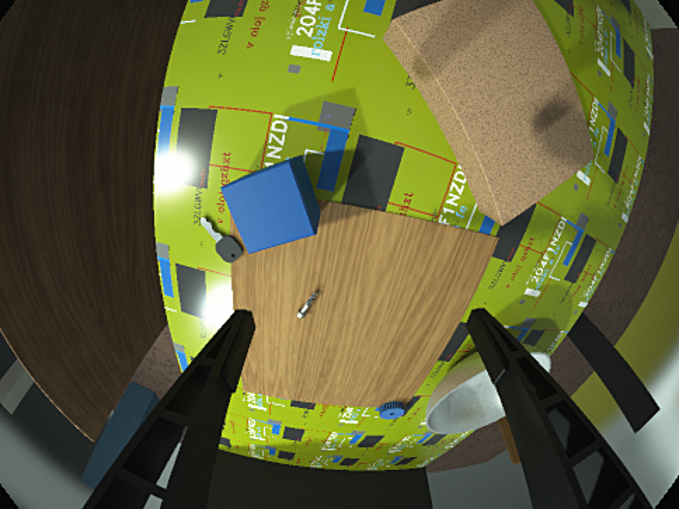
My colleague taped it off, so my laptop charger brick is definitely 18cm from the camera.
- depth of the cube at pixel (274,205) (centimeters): 15
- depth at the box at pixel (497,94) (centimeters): 13
